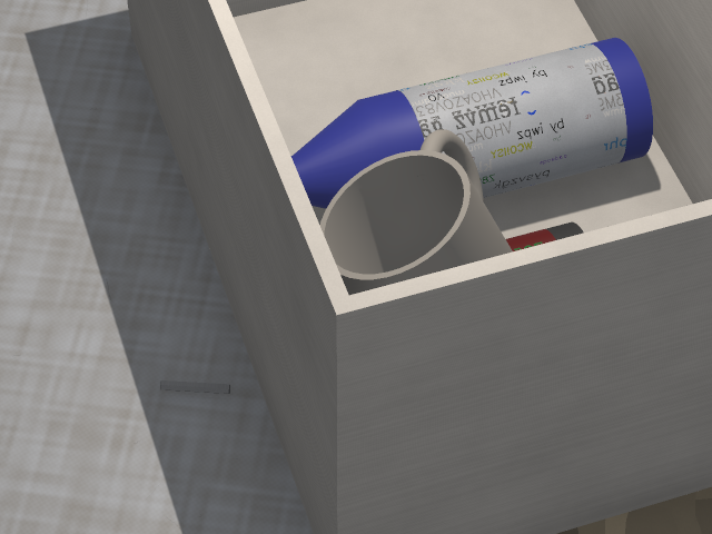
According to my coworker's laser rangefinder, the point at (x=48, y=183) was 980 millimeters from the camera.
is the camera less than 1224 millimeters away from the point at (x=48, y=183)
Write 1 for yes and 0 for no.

1

